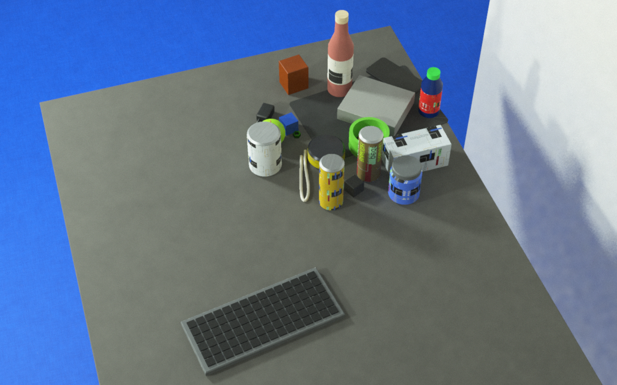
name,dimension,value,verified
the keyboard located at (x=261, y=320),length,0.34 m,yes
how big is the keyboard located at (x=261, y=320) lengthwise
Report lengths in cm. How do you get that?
True size = 34.0 cm (your figure)
Answer: 34.0 cm
